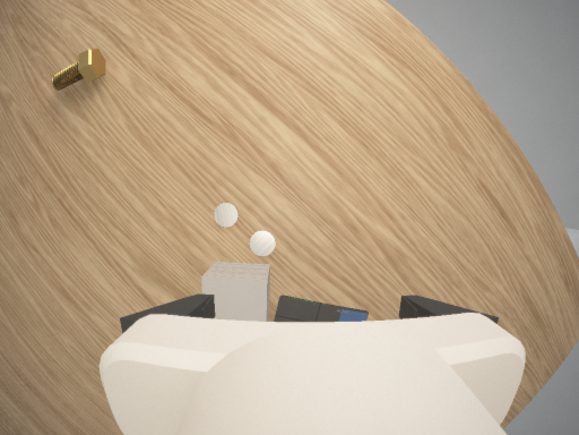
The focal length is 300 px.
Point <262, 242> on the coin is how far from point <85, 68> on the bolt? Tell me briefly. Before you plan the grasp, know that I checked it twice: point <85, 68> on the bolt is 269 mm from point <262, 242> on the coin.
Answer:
269 mm
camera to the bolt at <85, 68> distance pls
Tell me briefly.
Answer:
That's 238 mm.
